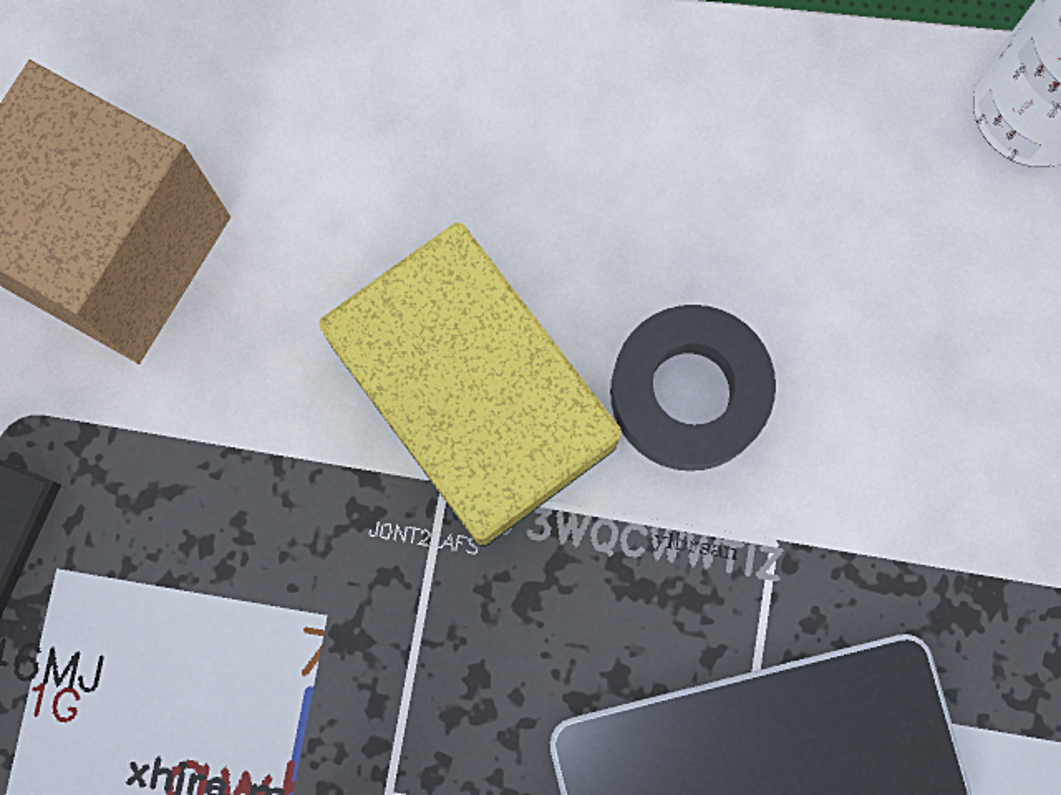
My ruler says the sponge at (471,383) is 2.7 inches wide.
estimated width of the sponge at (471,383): 2.7 inches
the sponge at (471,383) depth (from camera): 23.3 inches
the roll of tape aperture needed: 2.6 inches
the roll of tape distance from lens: 24.1 inches
